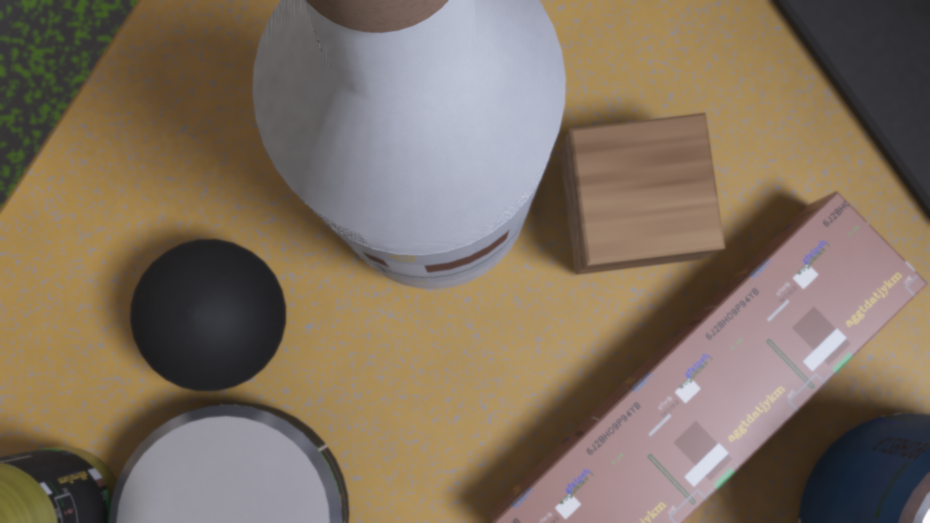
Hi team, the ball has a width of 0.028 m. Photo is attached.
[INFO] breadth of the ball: 0.028 m.
